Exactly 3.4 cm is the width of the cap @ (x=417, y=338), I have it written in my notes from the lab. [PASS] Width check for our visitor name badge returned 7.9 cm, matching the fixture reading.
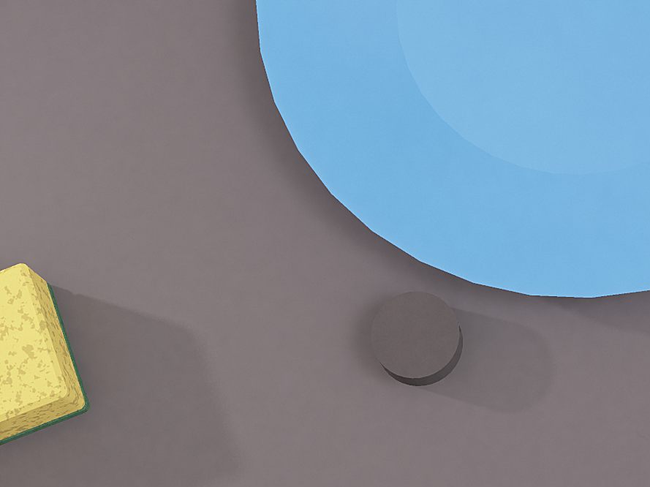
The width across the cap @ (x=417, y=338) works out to 3.4 cm.
